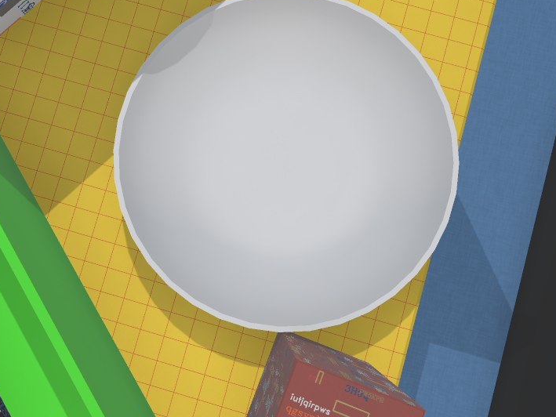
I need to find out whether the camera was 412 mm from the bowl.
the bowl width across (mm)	188
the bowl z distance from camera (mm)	534
